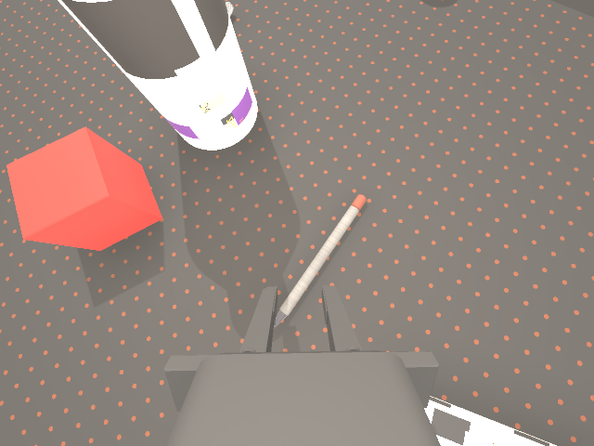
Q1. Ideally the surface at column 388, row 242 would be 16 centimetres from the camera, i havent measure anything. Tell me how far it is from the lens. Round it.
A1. The depth is 17 centimetres.

